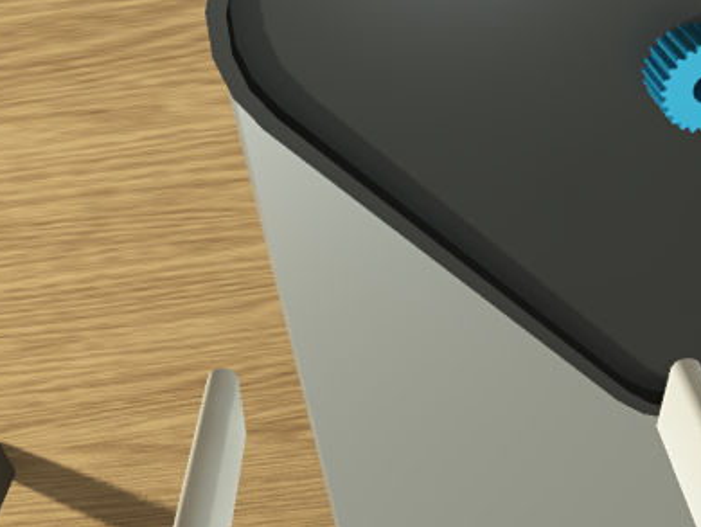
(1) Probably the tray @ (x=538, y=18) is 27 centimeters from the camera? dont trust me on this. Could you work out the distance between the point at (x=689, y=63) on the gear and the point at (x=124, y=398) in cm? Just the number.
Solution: 139.2
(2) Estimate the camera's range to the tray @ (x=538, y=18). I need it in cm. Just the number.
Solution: 24.1
